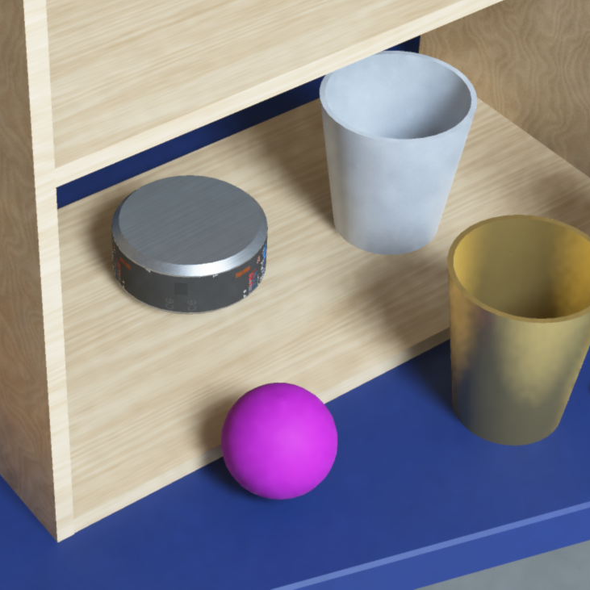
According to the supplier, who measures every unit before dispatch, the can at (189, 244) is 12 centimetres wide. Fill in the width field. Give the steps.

True size ≈ 12.0 cm (your figure)
No estimate is needed, so the answer is 12.0 cm.
